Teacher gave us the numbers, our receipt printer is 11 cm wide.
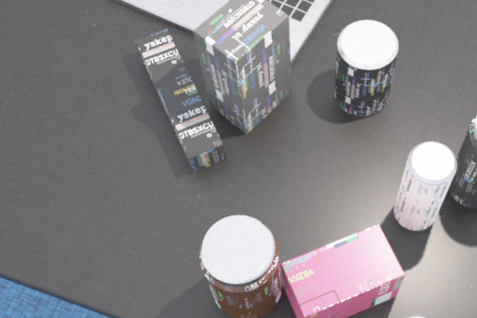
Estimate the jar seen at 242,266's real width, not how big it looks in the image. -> approx. 8 cm
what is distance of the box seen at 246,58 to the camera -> approx. 76.2 cm
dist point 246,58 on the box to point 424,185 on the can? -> approx. 24.7 cm
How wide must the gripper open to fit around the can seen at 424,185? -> approx. 4.9 cm
